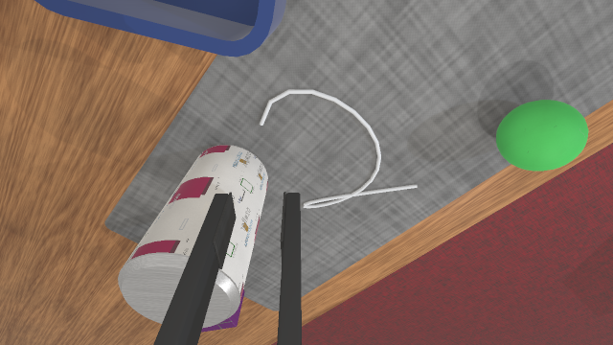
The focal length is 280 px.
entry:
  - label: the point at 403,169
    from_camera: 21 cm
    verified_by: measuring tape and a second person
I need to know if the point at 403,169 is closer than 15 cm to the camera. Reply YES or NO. NO.
